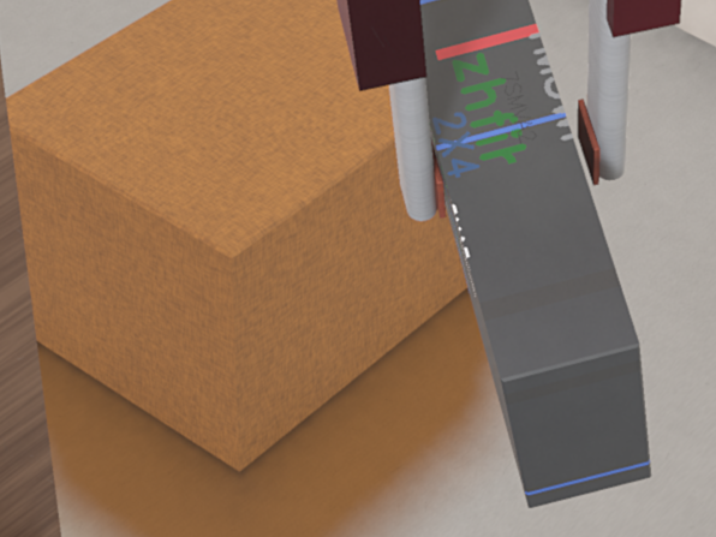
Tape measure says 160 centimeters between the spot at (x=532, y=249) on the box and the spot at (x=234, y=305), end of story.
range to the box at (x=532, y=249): 60.4 centimeters.
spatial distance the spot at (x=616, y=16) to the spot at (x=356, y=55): 7.5 centimeters.
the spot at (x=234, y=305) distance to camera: 219.2 centimeters.
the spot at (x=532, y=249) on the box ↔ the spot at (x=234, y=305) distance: 160 centimeters.
